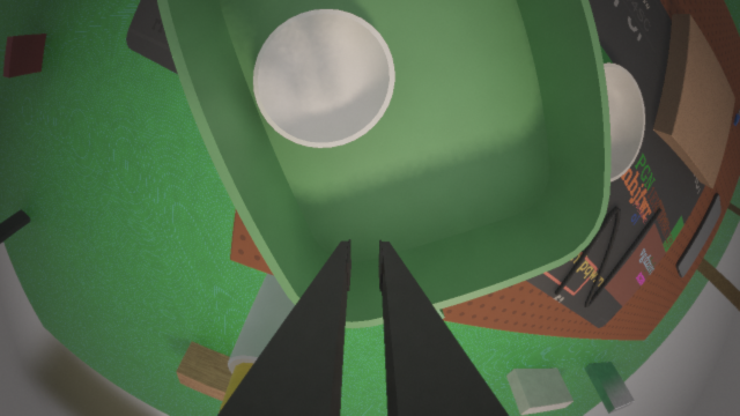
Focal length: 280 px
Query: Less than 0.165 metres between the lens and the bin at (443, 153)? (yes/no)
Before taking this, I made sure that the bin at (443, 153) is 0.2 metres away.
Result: No
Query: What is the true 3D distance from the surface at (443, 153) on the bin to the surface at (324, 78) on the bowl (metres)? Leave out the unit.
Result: 0.102
